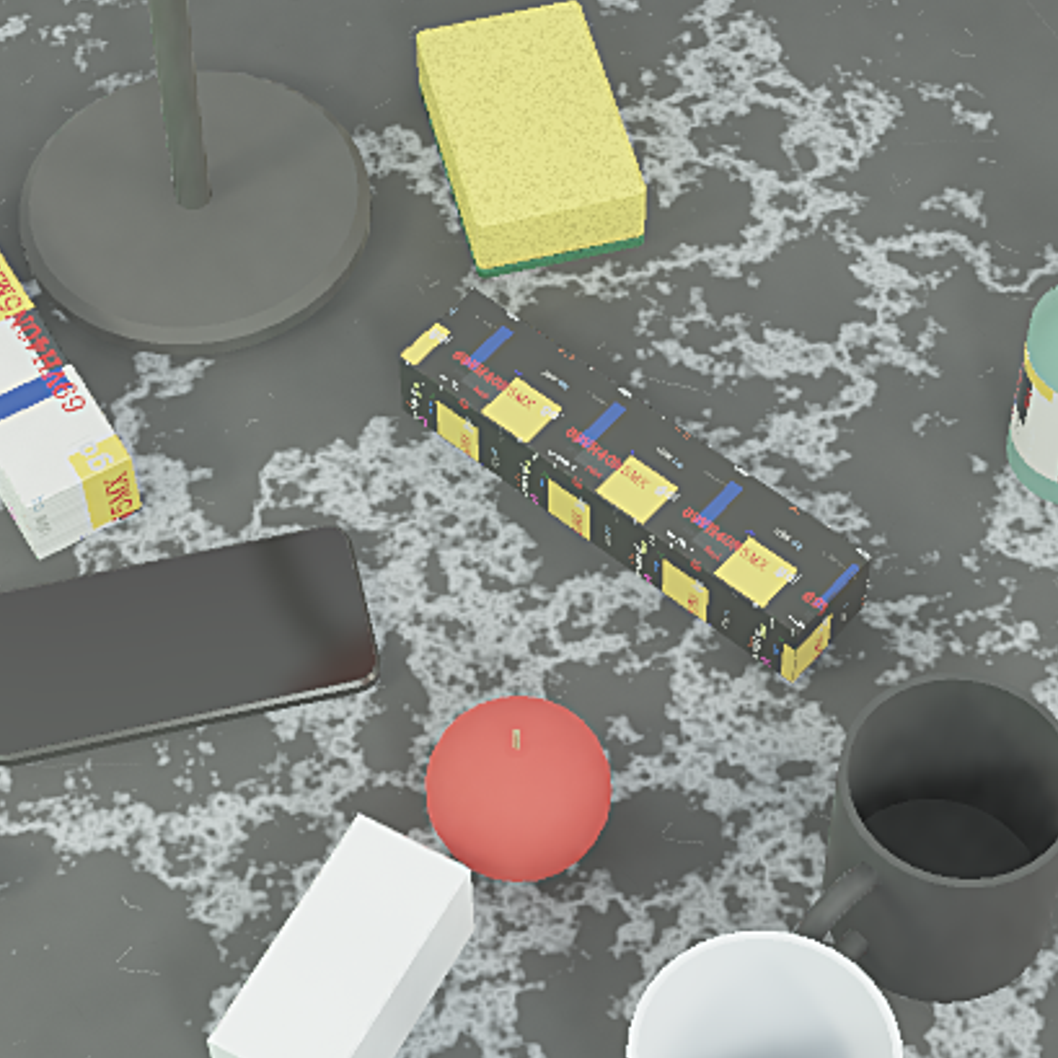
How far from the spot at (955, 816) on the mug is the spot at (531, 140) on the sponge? 13.5 inches
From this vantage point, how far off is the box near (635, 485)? 47.7 inches
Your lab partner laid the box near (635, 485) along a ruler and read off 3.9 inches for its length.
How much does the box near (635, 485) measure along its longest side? 3.9 inches
